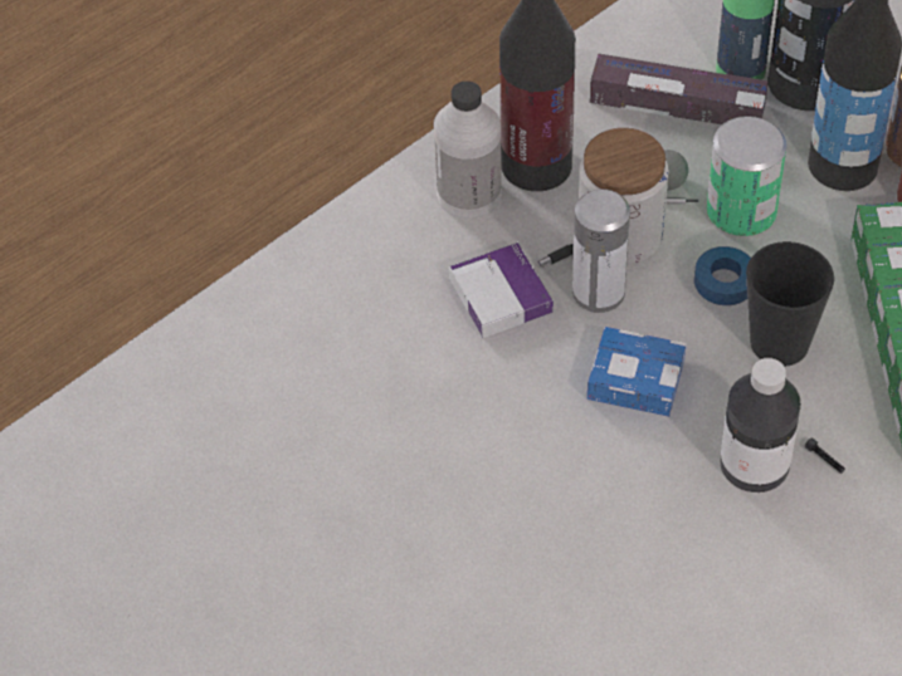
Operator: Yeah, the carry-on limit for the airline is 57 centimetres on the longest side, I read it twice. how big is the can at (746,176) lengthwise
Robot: 13 centimetres
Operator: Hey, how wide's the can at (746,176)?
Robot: 7 centimetres
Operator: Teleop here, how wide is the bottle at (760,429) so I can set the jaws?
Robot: 6 centimetres
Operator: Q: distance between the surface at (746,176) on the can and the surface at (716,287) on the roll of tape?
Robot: 11 centimetres
